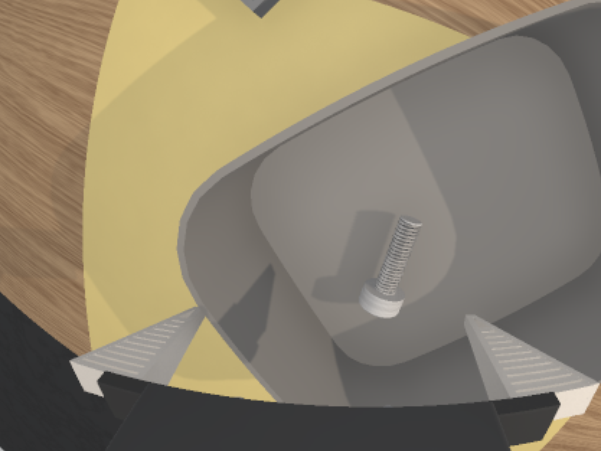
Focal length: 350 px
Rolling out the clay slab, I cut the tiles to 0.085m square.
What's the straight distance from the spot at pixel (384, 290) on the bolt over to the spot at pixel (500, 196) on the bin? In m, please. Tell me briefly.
Close to 0.08m.

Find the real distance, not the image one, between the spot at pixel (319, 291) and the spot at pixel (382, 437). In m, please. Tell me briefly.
Roughly 0.139m.

